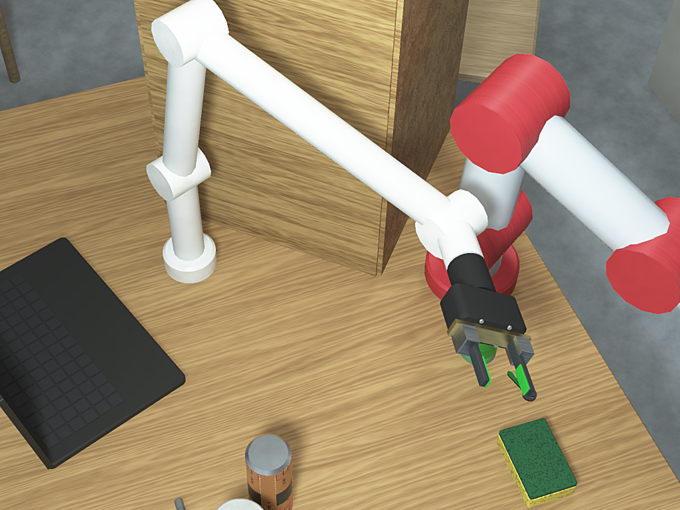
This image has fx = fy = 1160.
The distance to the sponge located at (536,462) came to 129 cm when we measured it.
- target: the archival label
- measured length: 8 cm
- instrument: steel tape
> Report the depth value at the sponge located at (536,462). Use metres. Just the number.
1.29
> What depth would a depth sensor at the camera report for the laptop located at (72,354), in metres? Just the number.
1.38
